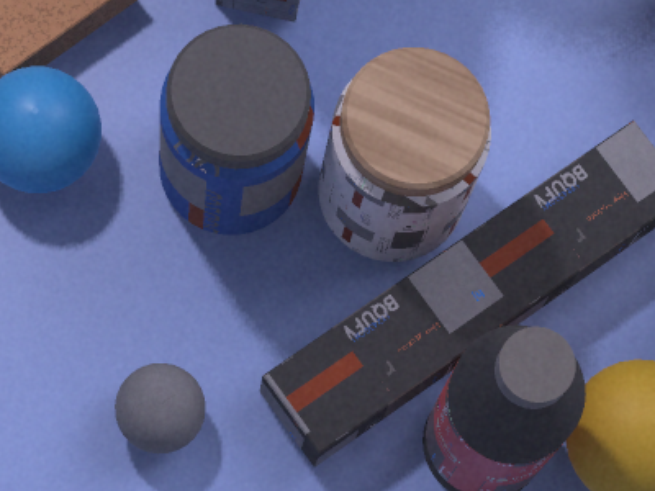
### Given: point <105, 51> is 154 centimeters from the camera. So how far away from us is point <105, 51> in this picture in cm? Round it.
154

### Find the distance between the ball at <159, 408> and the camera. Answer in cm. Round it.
143

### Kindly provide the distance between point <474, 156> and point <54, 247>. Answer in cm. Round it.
28

